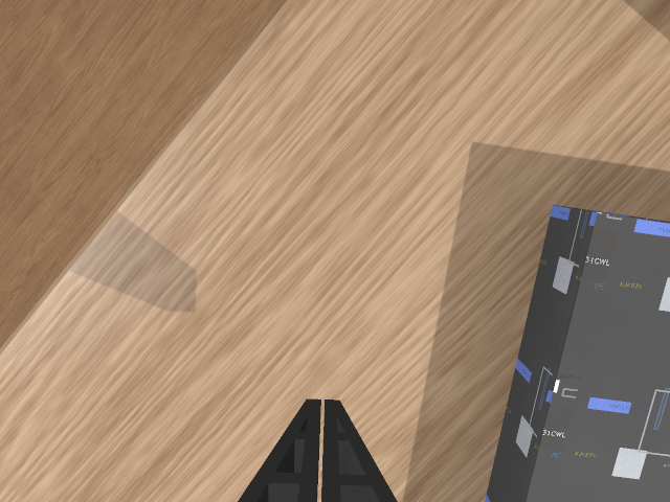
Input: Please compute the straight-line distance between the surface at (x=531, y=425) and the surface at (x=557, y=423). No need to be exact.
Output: 1 centimeter
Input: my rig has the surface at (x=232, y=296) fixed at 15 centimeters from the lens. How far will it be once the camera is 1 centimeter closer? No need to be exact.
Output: 14 centimeters
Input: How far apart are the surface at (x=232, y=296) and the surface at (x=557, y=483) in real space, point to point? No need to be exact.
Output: 11 centimeters
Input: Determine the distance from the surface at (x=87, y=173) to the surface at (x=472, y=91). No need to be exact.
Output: 69 centimeters
